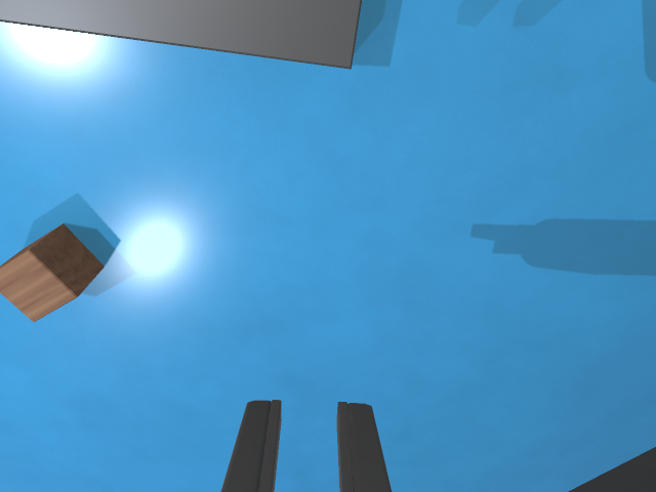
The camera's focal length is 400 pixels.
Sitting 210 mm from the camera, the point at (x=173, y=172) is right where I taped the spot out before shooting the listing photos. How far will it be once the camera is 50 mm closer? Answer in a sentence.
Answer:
That would be 160 mm.
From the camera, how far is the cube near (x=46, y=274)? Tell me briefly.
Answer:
Depth: 198 mm.
